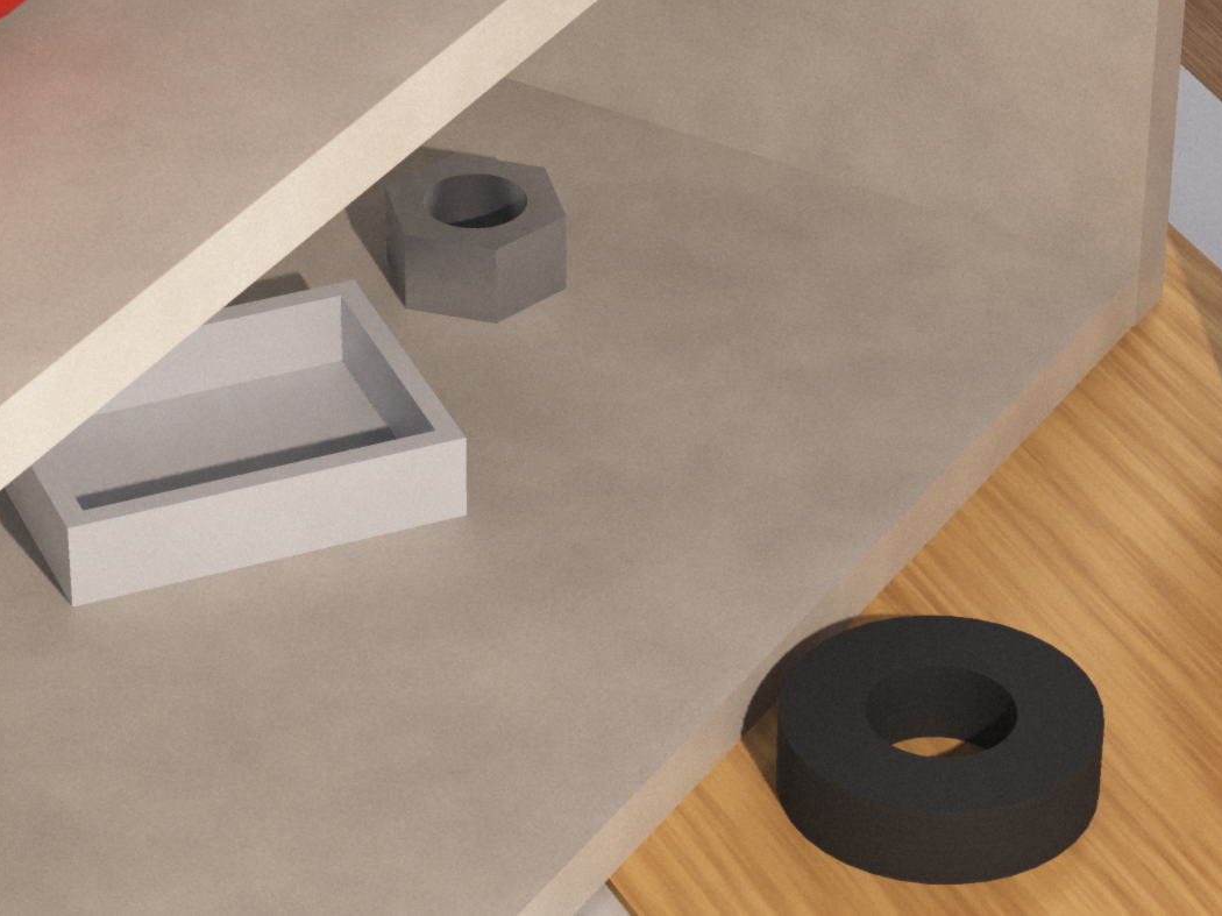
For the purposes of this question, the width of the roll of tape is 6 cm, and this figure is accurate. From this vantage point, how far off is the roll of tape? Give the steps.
Actual size = 6.0 cm (from the question)
Opposite edges: (776, 750), (1101, 750)
Size in the image = 1101 - 776 = 325 px
Focal length ≈ 5330 px
Distance = focal length · actual size / size in the image = 5330 · 6.0 / 325 = 98.4 cm
